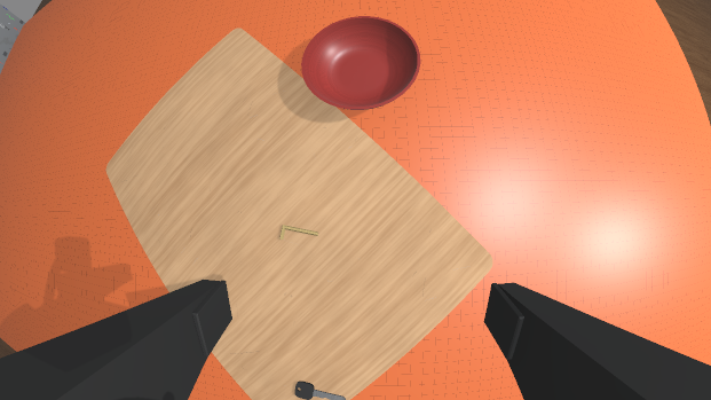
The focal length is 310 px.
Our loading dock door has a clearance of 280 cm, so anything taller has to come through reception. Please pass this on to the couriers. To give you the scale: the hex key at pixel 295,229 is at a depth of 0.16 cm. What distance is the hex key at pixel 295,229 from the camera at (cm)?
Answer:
It looks closer to 29.2 cm, so I'd double-check that 0.16 cm.
